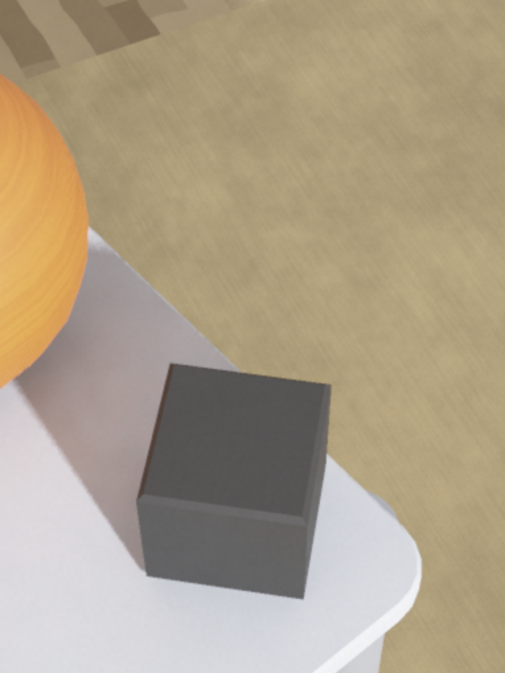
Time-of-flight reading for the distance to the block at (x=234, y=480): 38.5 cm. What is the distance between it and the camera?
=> That's given as 38.5 cm.
